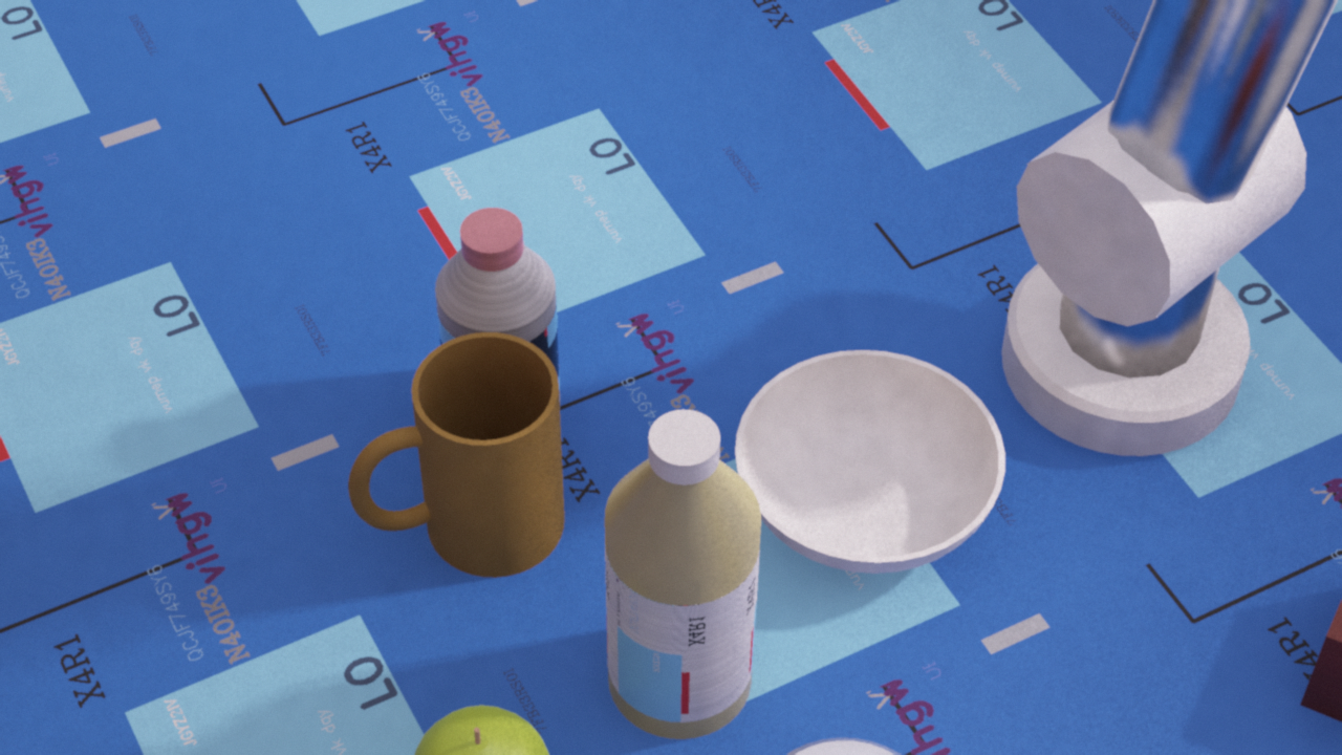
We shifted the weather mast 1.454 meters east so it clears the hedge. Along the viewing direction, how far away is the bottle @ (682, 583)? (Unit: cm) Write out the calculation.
Actual span: about 6.6 cm
Edge pixels: (606, 574), (757, 574)
Span in pixels = 757 - 606 = 151 px
Focal length: about 2440 px
Distance from the camera = focal length * actual span / span in pixels = 2440 * 6.6 / 151 = 106.6 cm
